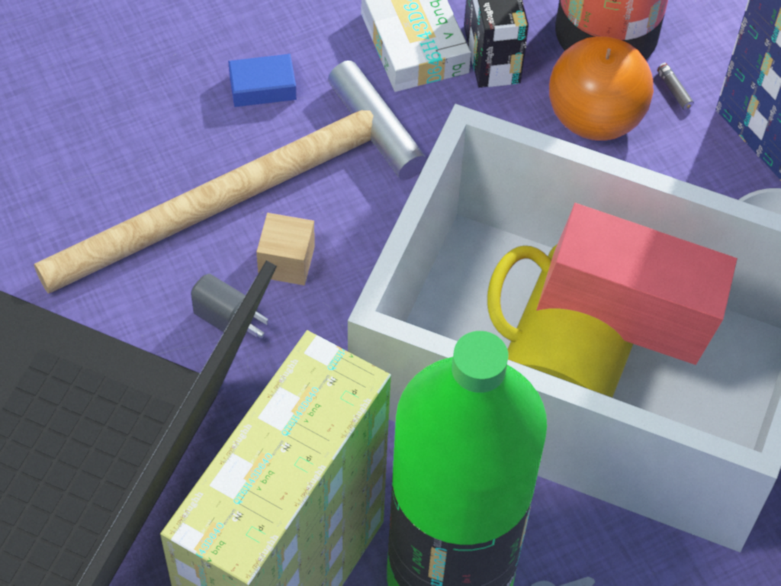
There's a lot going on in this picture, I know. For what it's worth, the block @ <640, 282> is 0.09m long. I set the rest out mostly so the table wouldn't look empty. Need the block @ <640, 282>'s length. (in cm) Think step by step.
Actual size = 9.0 cm, as given
So the length is 9.0 cm.
